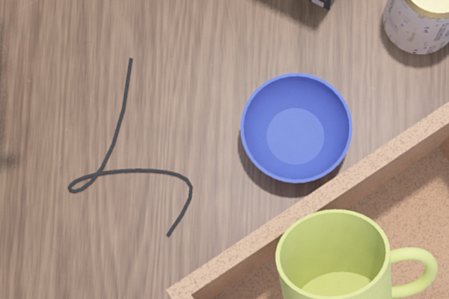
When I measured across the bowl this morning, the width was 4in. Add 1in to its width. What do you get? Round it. 5in
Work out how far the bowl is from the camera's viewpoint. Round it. 33in
